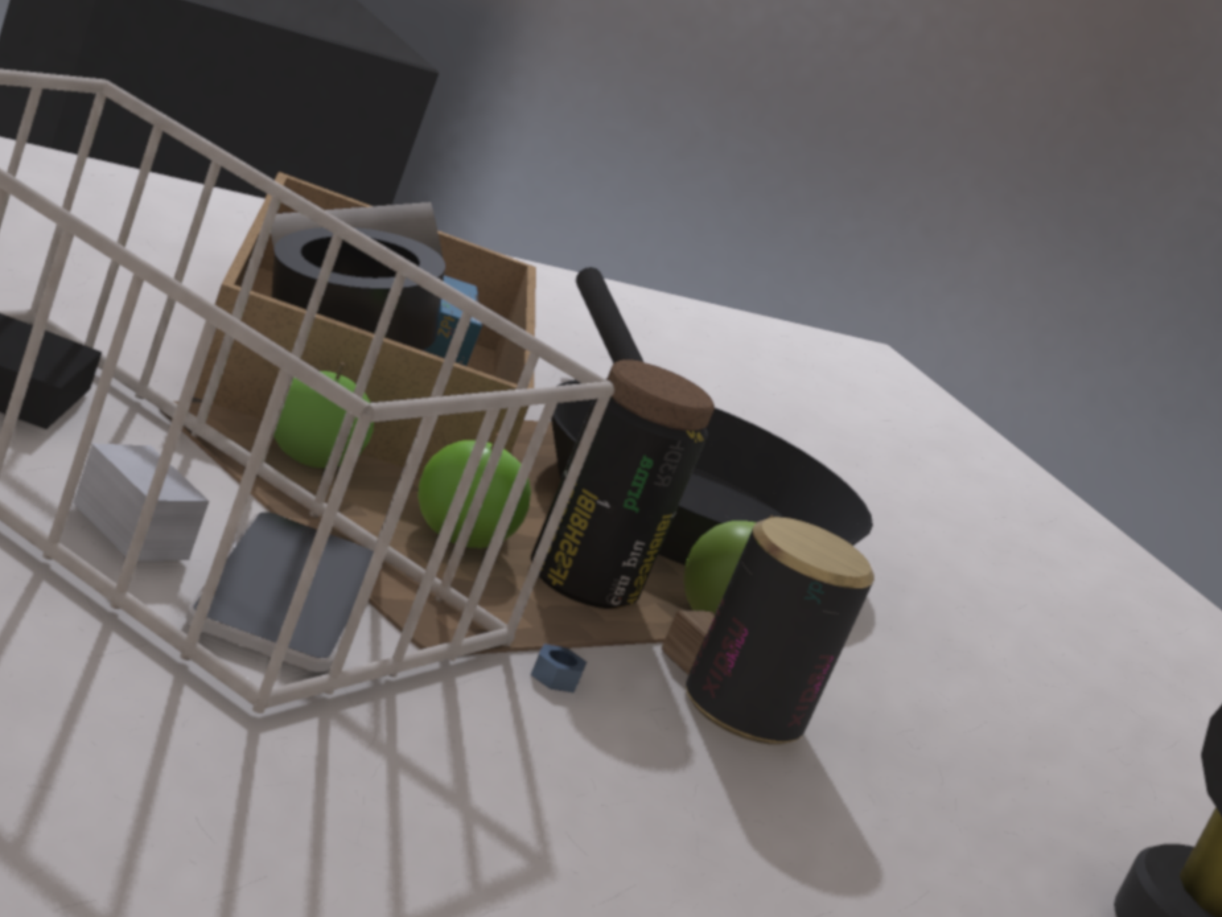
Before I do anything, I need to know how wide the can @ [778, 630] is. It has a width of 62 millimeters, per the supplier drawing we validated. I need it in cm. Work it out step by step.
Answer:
True span ≈ 6.2 cm (your figure)
No estimate is needed, so the answer is 6.2 cm.
